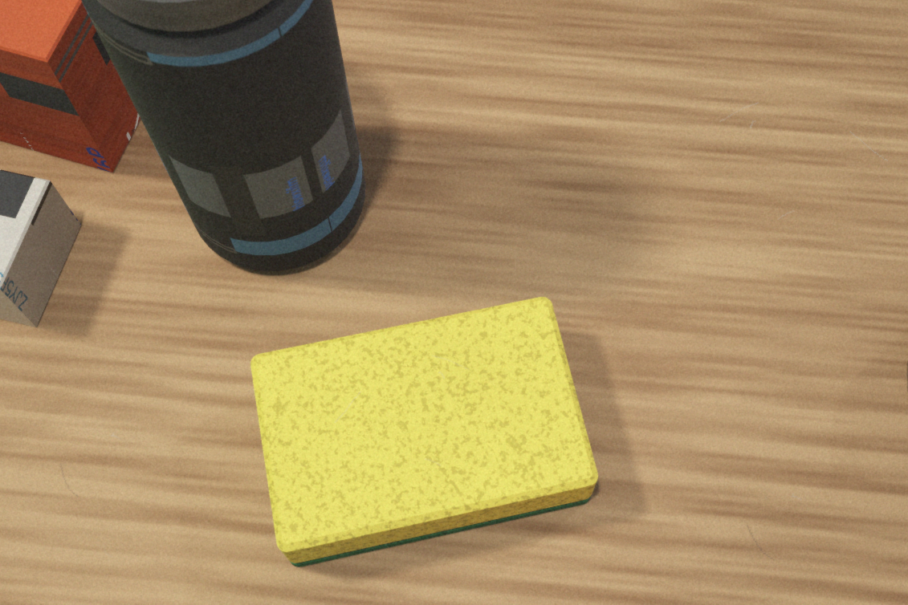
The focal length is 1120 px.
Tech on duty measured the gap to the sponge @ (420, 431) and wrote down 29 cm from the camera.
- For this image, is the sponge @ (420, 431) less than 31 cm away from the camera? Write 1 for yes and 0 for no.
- 1
